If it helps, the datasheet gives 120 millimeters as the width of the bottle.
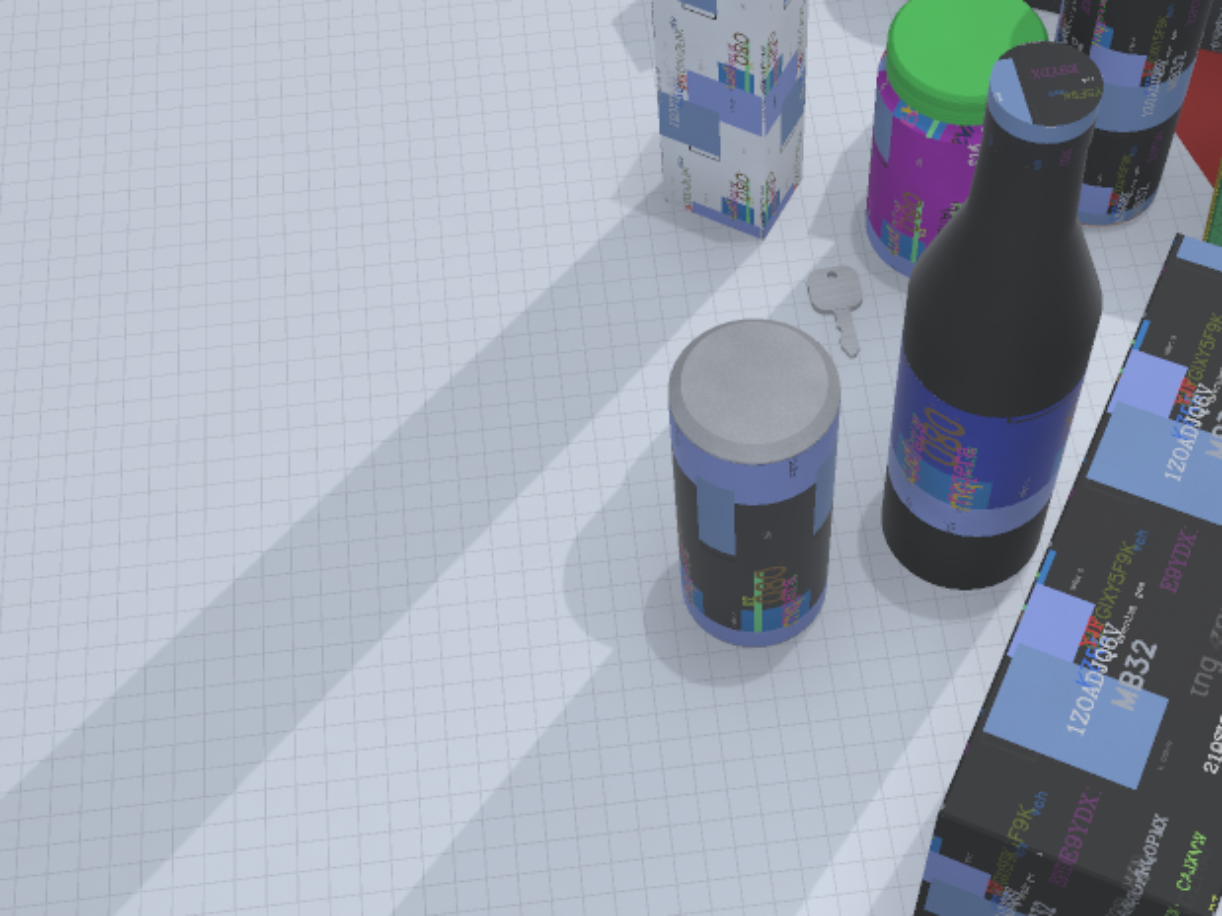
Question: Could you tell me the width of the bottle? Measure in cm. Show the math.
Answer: Real span = 12.0 cm, as given
There's nothing to calculate: the width is 12.0 cm.
